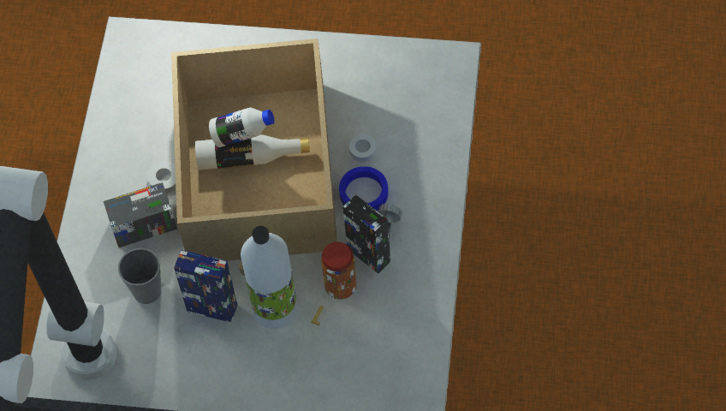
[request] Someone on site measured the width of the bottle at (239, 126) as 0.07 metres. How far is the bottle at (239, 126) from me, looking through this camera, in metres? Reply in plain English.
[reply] 4.22 metres.
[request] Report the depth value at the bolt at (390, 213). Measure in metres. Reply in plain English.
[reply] The camera is 4.22 metres from the bolt at (390, 213).
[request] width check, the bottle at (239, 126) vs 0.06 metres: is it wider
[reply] Yep
